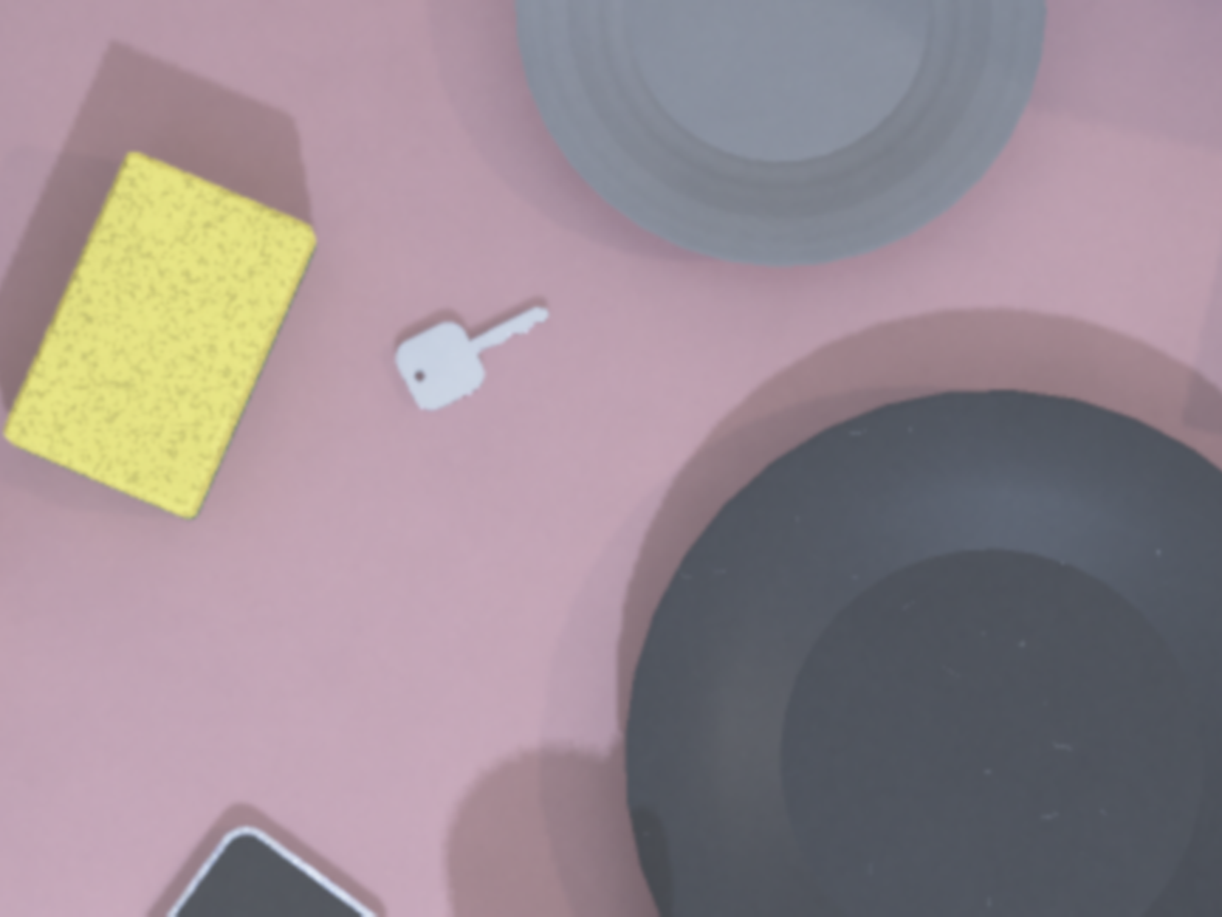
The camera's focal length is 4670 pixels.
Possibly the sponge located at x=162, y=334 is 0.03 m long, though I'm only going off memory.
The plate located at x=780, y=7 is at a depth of 1.65 m.
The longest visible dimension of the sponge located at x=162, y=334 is 0.11 m.
